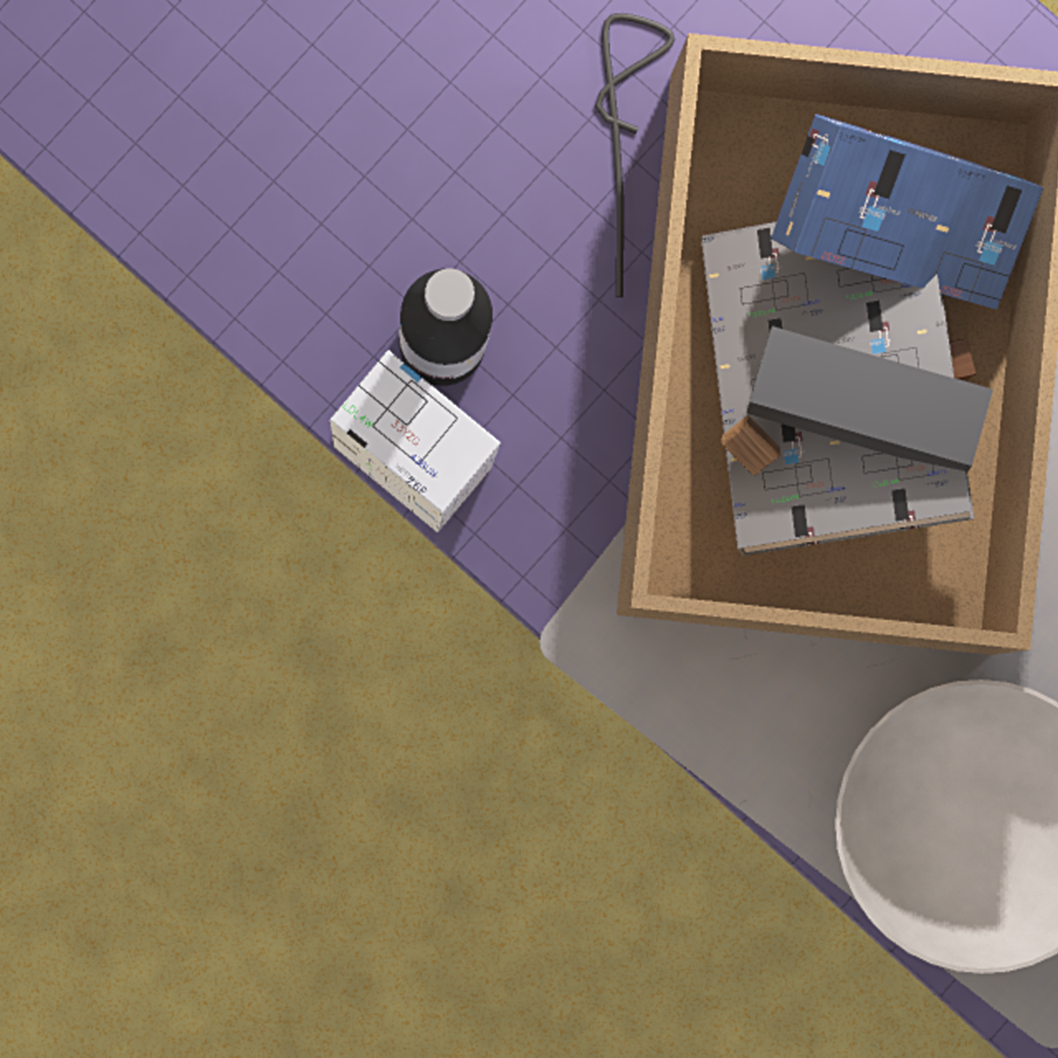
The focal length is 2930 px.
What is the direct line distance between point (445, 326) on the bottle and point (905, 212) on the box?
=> 33 cm
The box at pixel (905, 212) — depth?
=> 193 cm
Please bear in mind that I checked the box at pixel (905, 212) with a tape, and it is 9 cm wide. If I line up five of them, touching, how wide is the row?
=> 45 cm
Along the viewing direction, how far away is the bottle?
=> 189 cm
